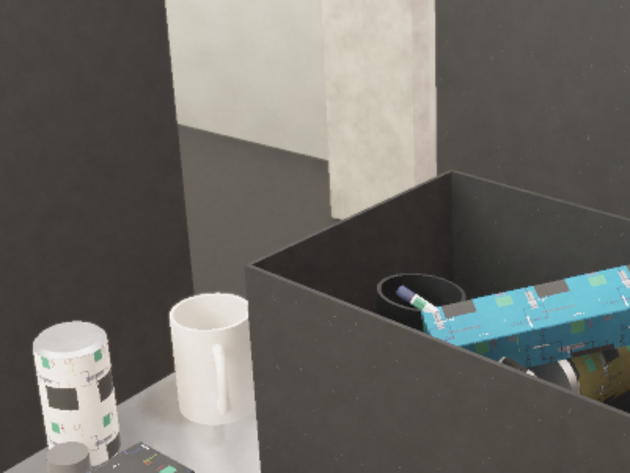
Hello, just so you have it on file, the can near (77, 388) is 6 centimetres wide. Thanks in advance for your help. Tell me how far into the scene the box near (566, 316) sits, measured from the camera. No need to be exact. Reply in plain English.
Depth: 93 centimetres.
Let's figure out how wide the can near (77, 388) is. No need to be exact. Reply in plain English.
6 centimetres wide.
